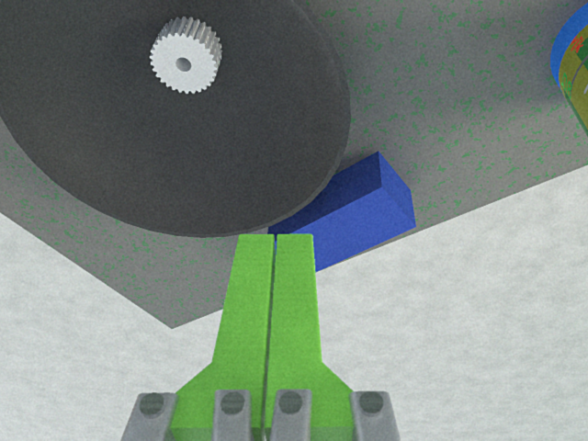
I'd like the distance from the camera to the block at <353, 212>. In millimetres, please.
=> about 308 mm
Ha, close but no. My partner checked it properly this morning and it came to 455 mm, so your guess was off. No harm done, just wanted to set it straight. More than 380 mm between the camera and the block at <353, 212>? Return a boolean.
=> true
